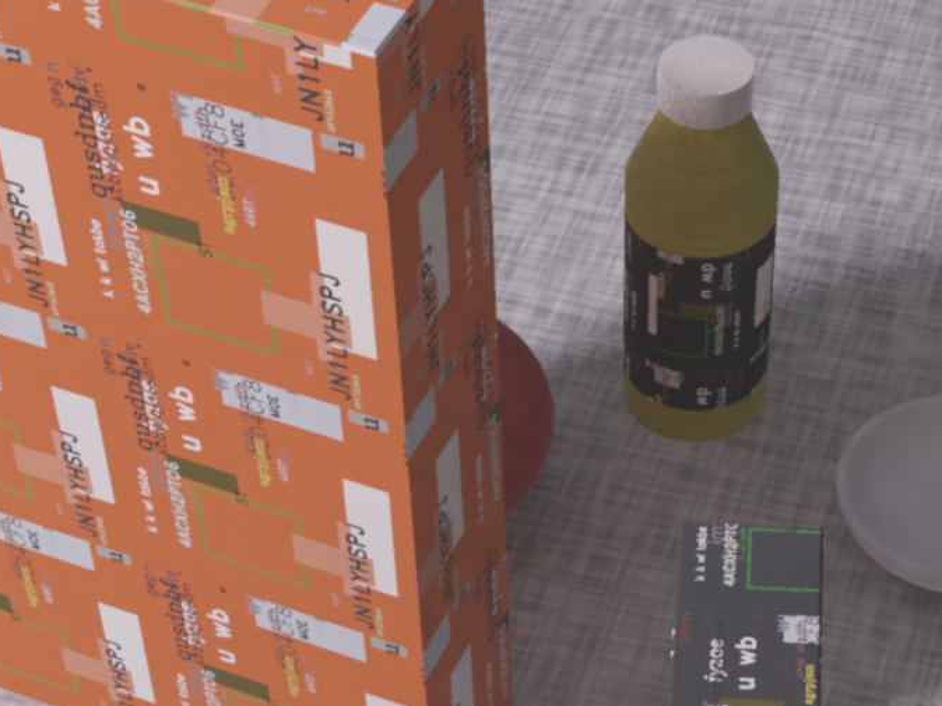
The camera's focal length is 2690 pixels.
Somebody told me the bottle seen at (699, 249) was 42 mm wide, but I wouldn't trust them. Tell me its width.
My estimate is 48 mm.
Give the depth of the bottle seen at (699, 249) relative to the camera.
860 mm or so.
